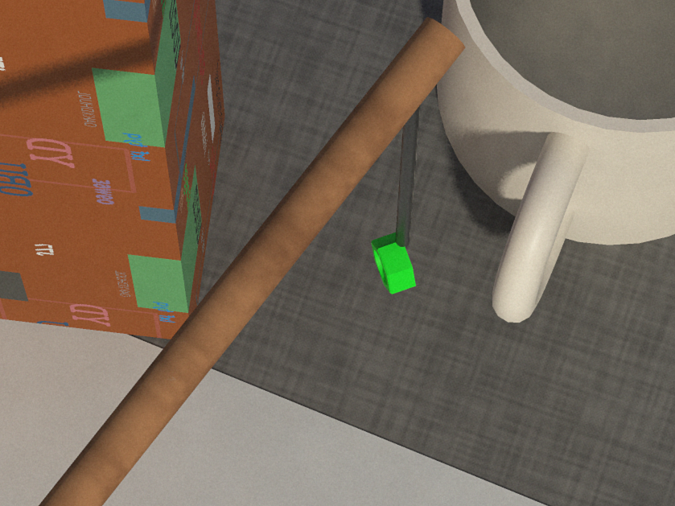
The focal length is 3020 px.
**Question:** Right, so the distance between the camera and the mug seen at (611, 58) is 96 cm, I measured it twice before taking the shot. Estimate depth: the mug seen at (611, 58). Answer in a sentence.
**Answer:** That's 96 cm.

